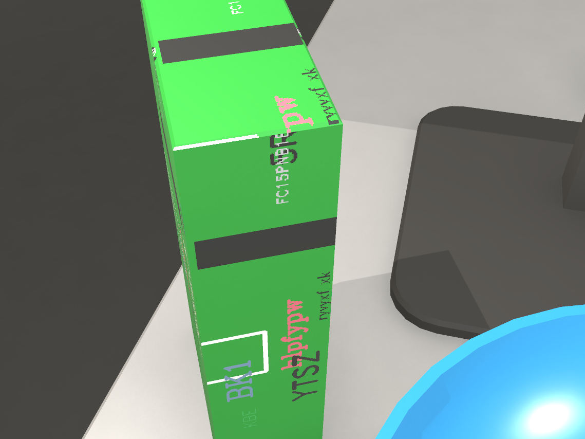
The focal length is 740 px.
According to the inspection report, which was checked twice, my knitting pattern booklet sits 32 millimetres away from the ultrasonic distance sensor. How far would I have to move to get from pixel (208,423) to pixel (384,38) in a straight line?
318 millimetres
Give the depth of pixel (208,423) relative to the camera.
318 millimetres
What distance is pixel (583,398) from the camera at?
194 millimetres
